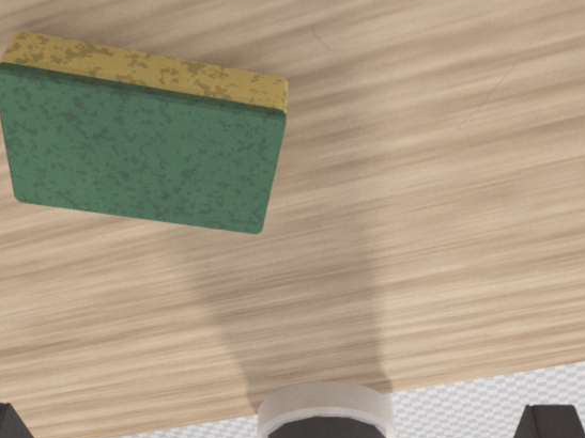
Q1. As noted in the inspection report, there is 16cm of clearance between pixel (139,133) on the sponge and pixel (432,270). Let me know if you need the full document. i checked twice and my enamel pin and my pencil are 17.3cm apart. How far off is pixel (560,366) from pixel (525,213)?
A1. 185.7cm

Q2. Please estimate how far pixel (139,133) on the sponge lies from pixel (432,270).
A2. 16cm

